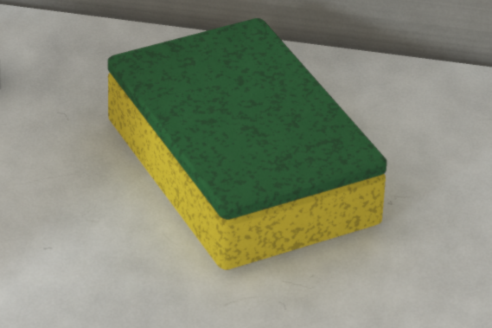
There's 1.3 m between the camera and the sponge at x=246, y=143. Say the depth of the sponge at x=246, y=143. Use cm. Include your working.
Distance from the camera = 130.0 cm, as given
So the depth is 130.0 cm.
